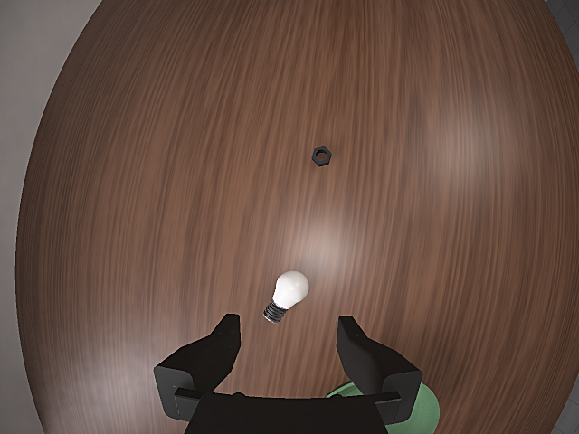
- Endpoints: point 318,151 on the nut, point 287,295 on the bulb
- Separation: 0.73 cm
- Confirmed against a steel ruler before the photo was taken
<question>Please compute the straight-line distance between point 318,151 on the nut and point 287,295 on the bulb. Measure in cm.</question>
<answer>I think there's been a mix-up: it looks like 13.1 cm, not 0.73 cm.</answer>
